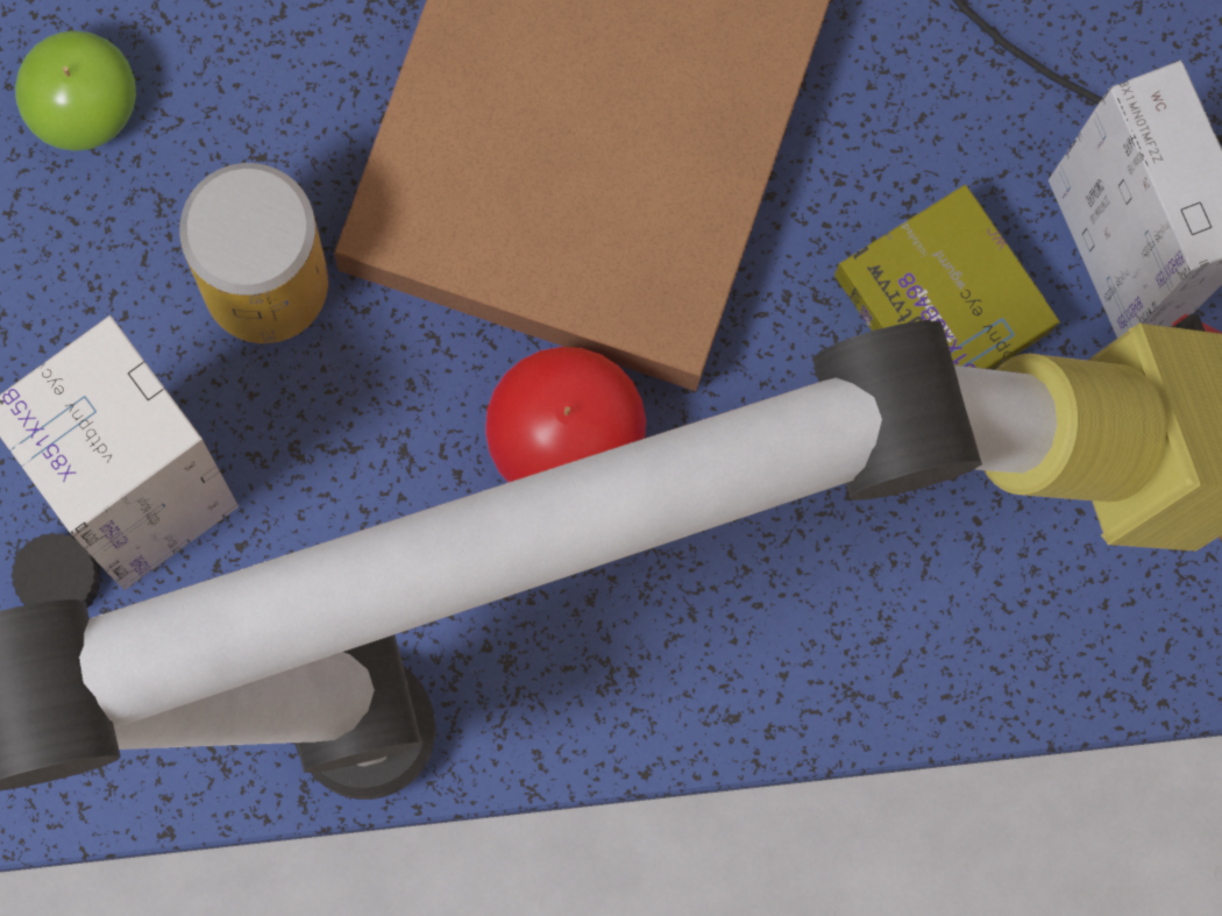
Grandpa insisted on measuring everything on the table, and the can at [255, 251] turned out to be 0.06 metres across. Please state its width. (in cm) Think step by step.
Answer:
Physical size ≈ 6.0 cm (as stated)
So the width is 6.0 cm.
